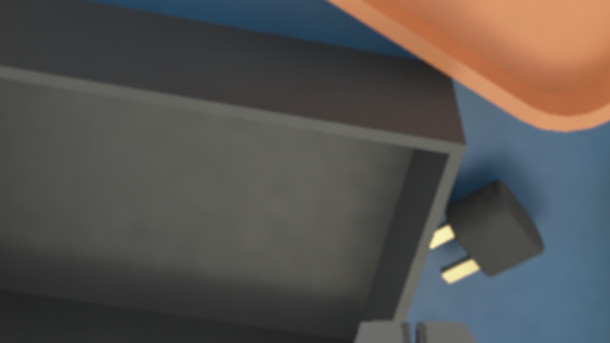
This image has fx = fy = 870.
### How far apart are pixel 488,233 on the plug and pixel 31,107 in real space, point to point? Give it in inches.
around 7.5in

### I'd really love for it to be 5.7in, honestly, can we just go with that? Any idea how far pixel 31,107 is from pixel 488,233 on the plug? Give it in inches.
around 7.5in

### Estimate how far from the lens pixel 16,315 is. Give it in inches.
around 15.6in

